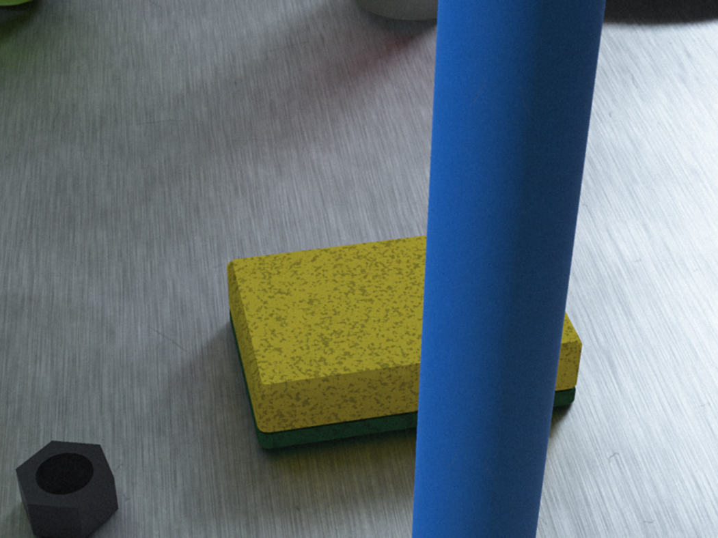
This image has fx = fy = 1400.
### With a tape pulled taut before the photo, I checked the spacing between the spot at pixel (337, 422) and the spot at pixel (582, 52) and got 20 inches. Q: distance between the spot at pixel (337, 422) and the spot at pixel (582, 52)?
20 inches.

